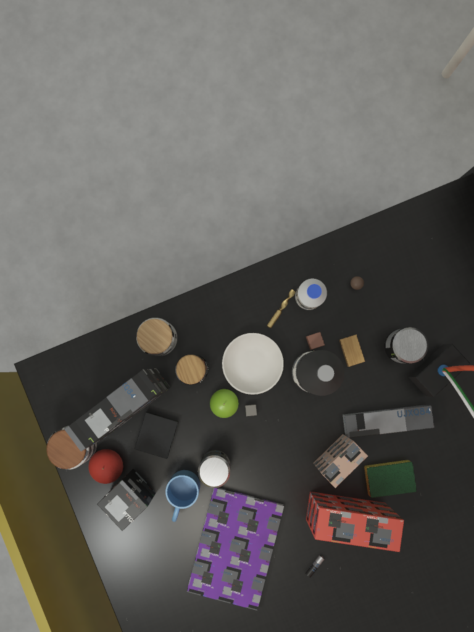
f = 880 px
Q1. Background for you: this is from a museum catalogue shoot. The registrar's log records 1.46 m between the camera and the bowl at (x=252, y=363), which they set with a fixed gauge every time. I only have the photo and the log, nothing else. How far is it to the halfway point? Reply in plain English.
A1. It works out to 0.73 m.

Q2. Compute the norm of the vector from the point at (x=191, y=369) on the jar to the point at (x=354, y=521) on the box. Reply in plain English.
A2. 0.33 m

